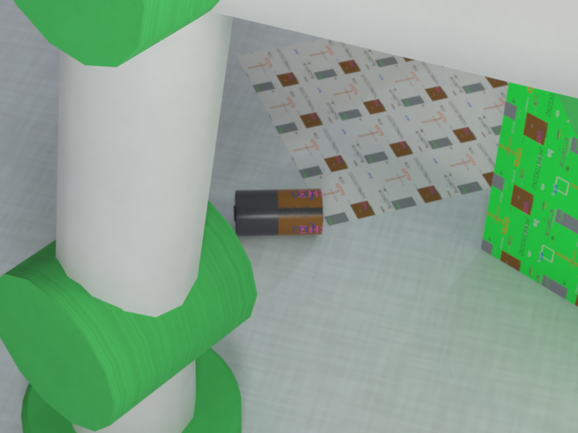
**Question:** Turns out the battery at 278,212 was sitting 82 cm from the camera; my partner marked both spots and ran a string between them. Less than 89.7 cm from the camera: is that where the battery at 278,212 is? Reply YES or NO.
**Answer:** YES

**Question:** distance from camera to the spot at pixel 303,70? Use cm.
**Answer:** Measured from the camera, the spot at pixel 303,70 is 94.8 cm away.

